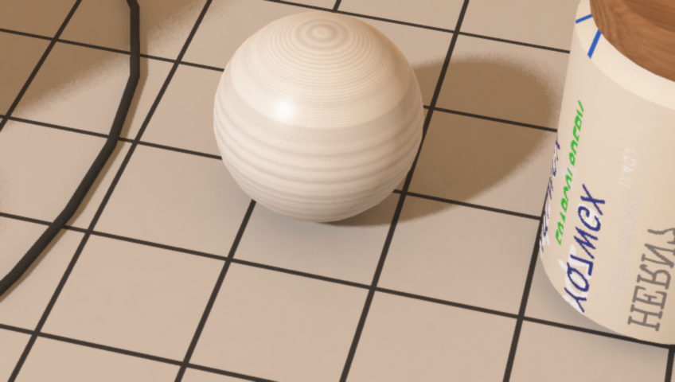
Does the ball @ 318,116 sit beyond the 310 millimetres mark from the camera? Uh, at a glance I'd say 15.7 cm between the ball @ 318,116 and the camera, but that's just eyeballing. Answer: Yes.
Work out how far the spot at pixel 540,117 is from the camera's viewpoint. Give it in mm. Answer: I'd say 608 millimetres.
